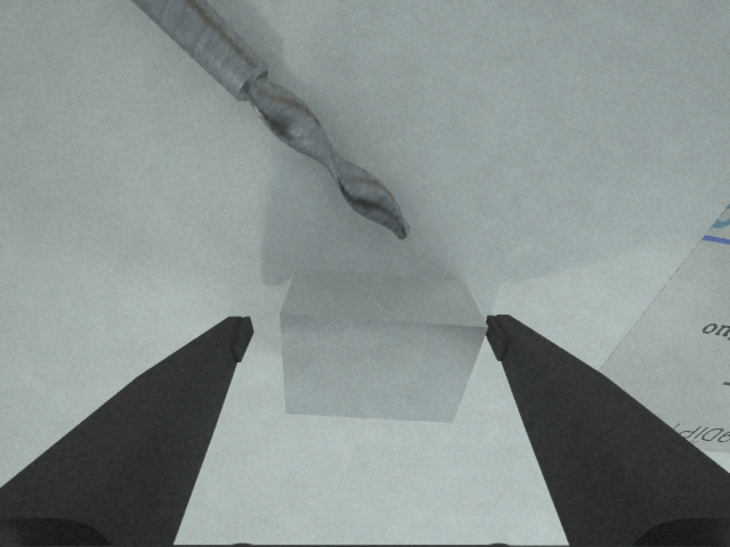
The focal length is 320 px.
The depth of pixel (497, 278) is 124 mm.
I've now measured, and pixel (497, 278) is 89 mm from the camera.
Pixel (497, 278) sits 89 mm from the camera.
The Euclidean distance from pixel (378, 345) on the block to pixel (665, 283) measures 85 mm.
